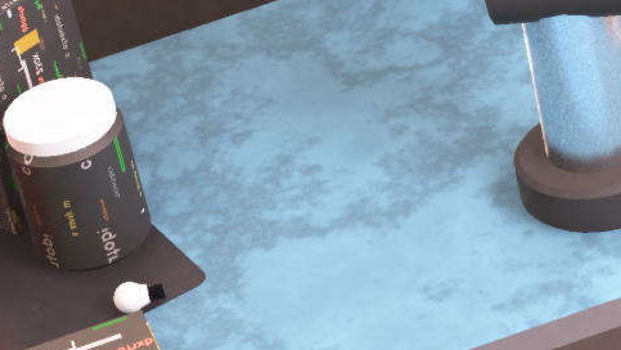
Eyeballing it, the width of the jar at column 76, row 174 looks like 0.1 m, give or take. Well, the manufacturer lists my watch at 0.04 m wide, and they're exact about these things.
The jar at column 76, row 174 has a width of 0.08 m.
